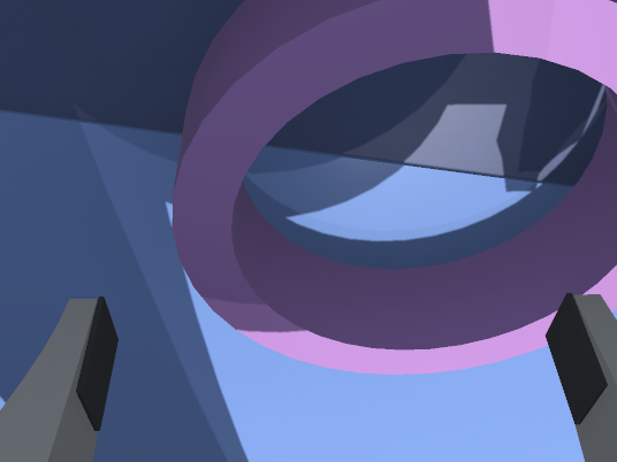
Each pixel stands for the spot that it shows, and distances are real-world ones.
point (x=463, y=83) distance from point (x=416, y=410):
128mm
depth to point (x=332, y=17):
88mm
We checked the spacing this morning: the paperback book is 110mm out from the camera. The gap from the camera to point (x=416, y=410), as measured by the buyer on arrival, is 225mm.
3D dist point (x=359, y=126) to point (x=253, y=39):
41mm
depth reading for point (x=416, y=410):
225mm
